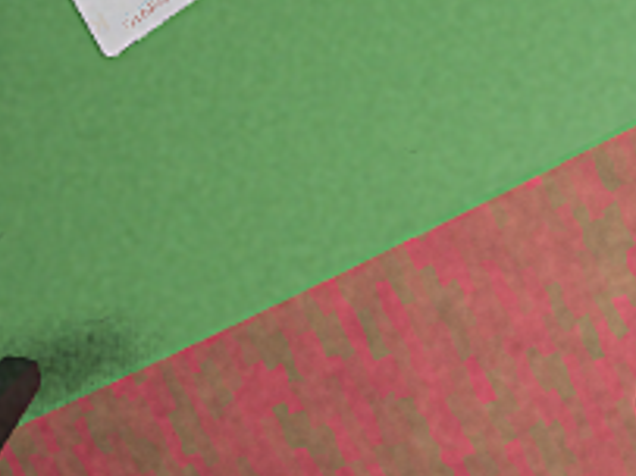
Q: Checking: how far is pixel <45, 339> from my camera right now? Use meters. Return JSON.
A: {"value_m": 0.226}
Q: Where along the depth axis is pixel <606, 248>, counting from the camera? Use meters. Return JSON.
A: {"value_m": 0.988}
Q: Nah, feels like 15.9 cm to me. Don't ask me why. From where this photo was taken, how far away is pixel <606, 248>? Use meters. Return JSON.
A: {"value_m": 0.988}
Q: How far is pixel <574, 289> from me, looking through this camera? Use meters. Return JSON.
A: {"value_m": 0.992}
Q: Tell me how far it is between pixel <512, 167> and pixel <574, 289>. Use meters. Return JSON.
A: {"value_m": 0.843}
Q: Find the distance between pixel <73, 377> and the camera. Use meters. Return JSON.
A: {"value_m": 0.224}
